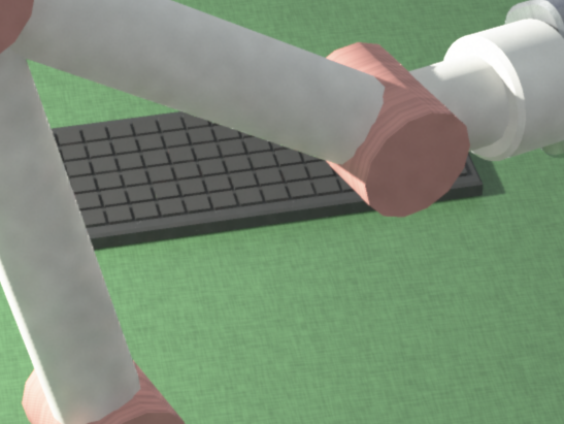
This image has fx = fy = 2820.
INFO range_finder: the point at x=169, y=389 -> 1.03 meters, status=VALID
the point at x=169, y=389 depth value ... 1.03 meters
